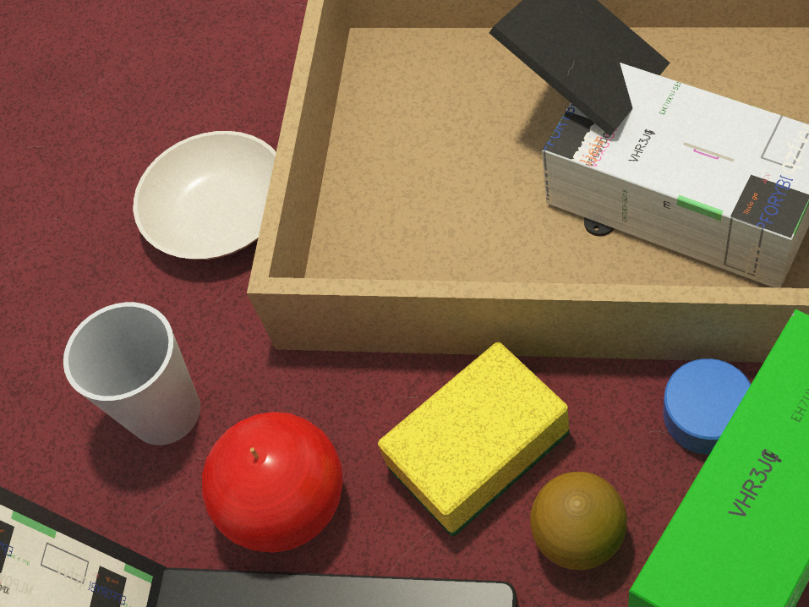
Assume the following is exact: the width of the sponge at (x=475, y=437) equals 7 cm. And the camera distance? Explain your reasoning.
Actual size = 7.0 cm (your figure)
Endpoints: (437, 392), (516, 480)
Size in the image = √((516 − 437)² + (480 − 392)²) = 118 px
Focal length ≈ 1200 px
Distance = focal length × actual size ÷ size in the image = 1200 × 7.0 ÷ 118 = 71.2 cm
